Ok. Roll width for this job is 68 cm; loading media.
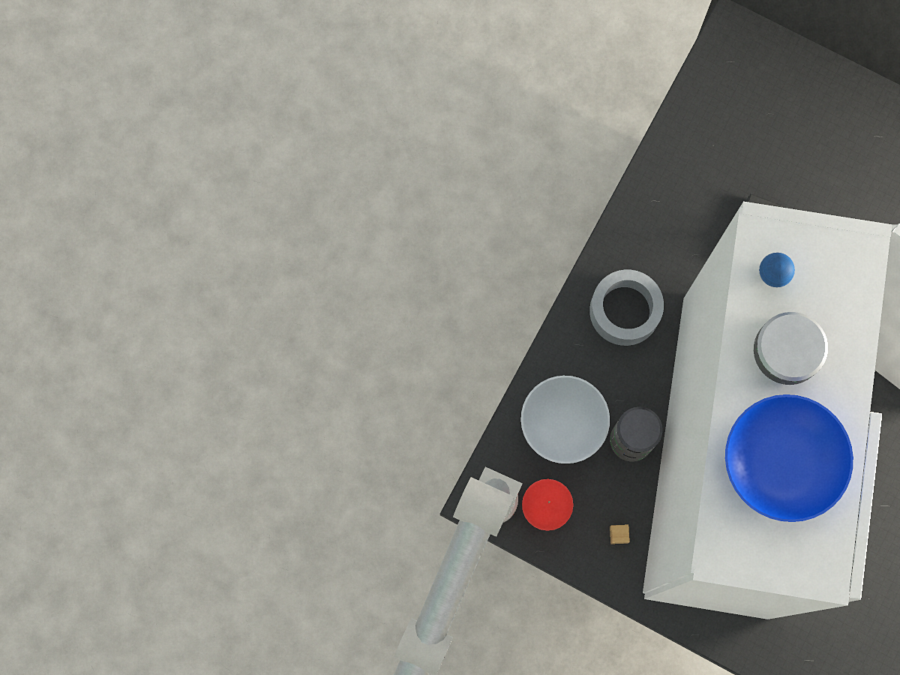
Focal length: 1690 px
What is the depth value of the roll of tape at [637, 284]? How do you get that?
Actual size ≈ 10.6 cm
Opposite edges: (595, 292), (658, 323)
Size in pixels = sqrt((658 - 595)^2 + (323 - 292)^2) = 70 px
Distance from the camera = focal length * actual size / size in pixels = 1690 * 10.6 / 70 = 255.9 cm
